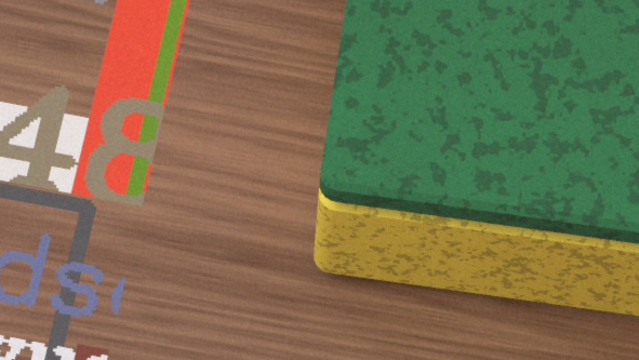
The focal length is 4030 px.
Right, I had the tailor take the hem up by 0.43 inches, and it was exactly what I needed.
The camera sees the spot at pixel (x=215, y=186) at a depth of 24.3 inches.
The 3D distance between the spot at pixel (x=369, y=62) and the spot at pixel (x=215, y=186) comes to 1.6 inches.
